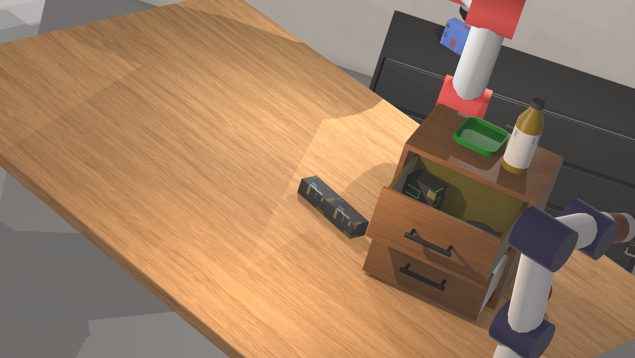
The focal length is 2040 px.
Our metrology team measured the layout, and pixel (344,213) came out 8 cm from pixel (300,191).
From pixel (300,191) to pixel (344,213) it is 8 cm.
